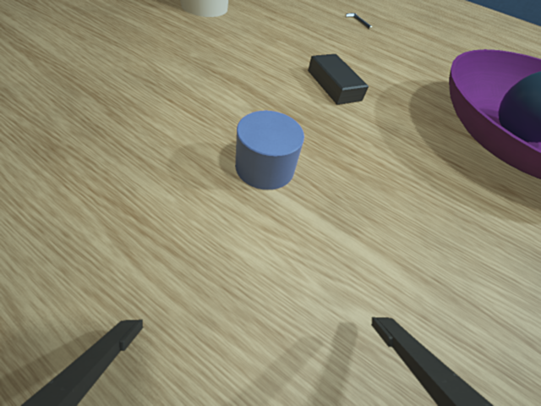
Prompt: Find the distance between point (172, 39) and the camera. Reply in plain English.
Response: The depth is 284 mm.

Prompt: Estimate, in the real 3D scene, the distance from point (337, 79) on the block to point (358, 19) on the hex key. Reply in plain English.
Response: 194 mm or so.

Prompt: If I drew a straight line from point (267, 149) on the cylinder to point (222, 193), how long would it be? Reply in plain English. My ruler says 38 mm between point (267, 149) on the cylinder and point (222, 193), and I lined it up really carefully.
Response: 38 mm

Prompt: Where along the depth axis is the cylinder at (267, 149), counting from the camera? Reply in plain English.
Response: Depth: 148 mm.

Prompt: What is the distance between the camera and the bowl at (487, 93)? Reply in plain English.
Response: It's 258 mm away.

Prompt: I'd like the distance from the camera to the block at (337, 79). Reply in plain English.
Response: 228 mm from the camera.

